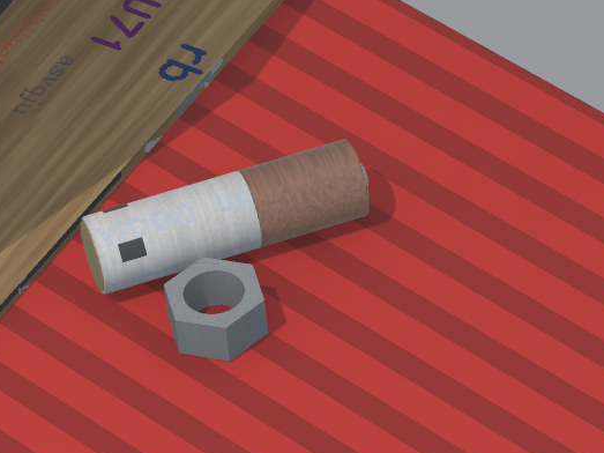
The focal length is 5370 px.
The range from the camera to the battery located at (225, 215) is 95cm.
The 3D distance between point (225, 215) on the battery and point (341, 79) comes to 5cm.
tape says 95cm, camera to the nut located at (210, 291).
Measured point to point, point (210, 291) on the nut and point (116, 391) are 3cm apart.
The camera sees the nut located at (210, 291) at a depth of 95cm.
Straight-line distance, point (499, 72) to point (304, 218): 6cm.
